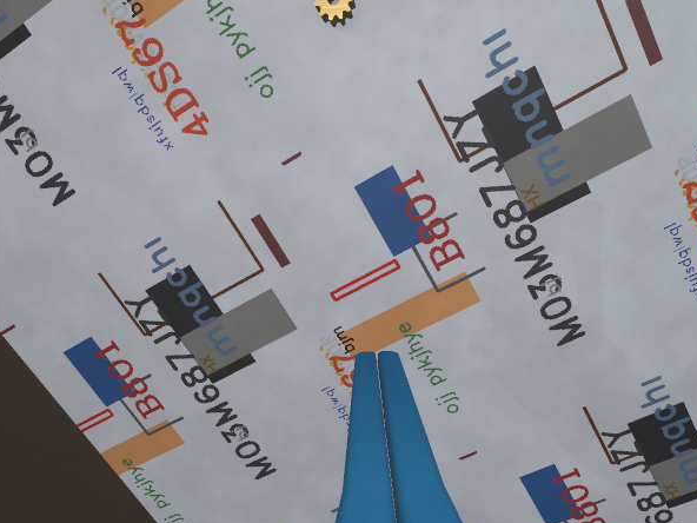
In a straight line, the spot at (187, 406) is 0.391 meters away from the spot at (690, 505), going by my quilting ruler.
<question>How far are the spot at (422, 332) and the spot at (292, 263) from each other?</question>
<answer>0.103 meters</answer>
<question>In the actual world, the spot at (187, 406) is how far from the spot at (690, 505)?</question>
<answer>0.391 meters</answer>
